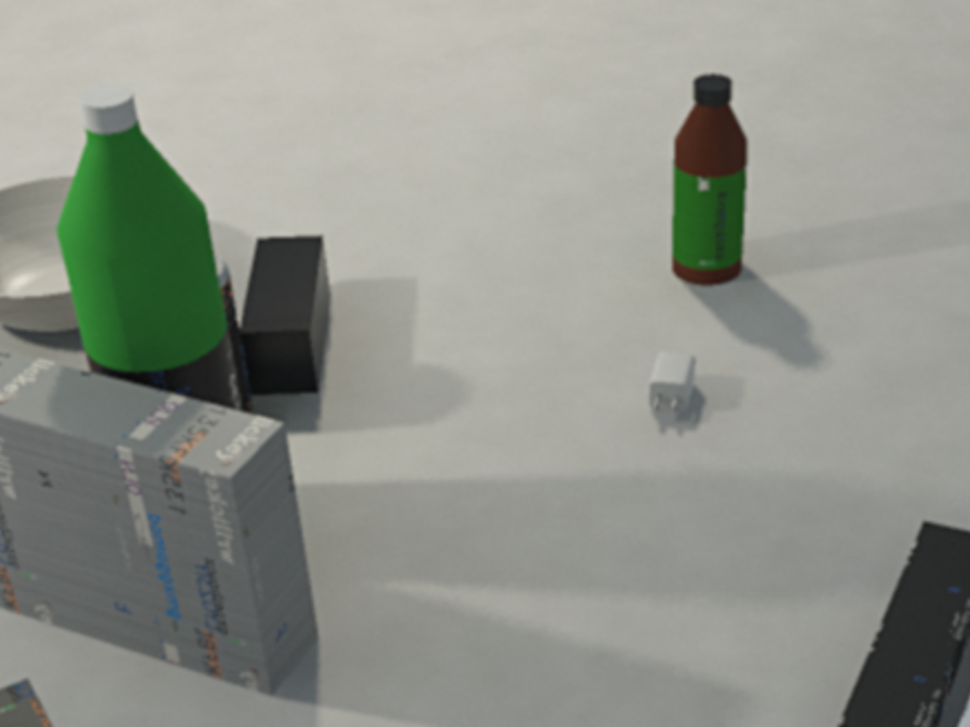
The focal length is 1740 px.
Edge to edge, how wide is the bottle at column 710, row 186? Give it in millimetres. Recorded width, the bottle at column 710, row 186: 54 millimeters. 54 millimeters.
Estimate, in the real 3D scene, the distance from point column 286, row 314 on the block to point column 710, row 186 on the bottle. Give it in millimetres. ~338 millimeters.
